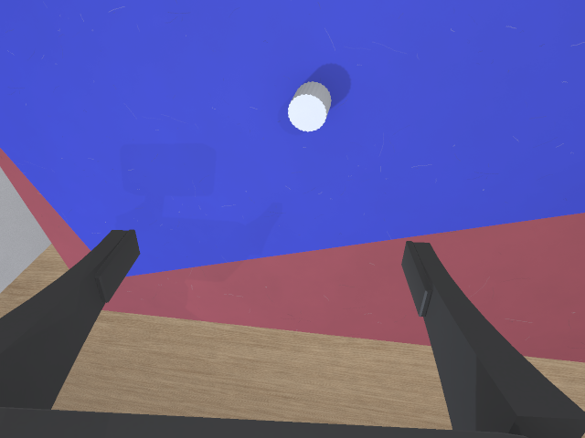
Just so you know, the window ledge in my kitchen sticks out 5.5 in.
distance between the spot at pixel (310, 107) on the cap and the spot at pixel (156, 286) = 12 in
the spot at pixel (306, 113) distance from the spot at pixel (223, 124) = 3 in
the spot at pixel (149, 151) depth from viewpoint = 12.9 in
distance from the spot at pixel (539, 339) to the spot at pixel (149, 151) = 15.9 in
